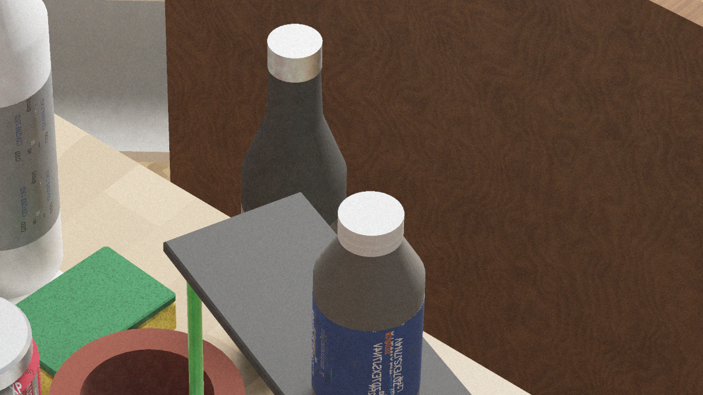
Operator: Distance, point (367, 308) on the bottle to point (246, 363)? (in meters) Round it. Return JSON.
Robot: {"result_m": 0.4}
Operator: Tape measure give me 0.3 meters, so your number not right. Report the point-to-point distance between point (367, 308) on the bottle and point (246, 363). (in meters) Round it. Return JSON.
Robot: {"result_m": 0.3}
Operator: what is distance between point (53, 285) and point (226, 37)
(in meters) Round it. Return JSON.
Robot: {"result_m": 0.3}
